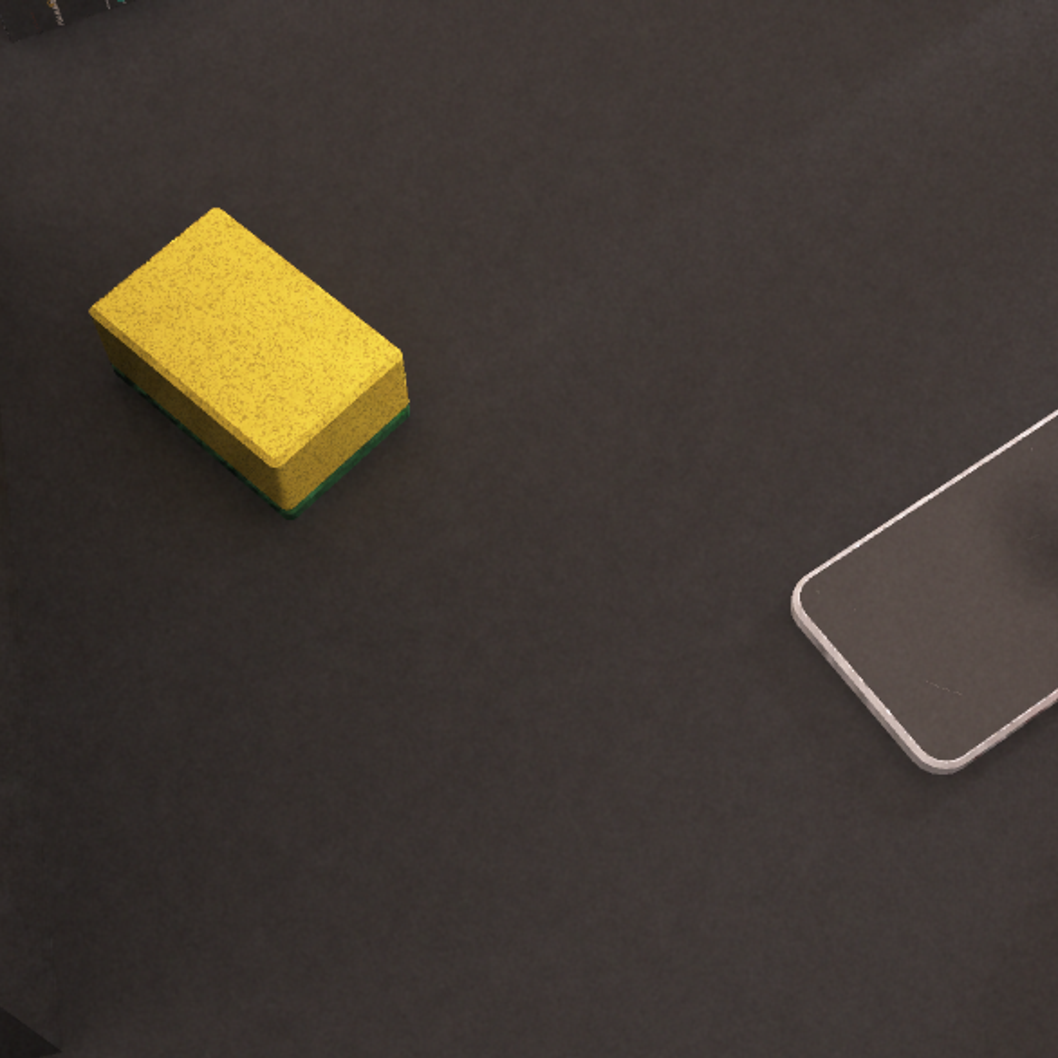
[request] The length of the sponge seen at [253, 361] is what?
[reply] About 0.094 m.
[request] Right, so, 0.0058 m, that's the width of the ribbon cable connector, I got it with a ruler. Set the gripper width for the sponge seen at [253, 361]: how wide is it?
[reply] About 0.063 m.
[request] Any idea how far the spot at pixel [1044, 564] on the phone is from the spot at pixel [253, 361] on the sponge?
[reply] About 0.257 m.
